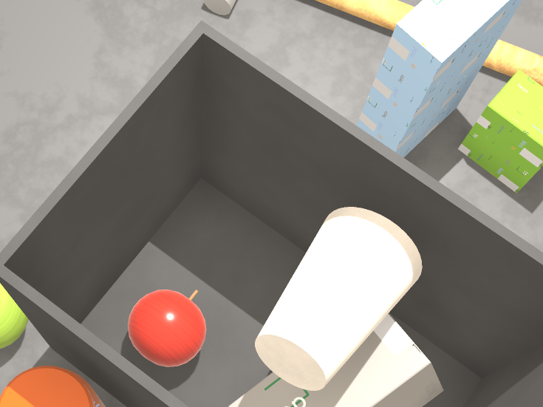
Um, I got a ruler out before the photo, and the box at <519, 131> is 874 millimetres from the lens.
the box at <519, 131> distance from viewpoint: 874 millimetres
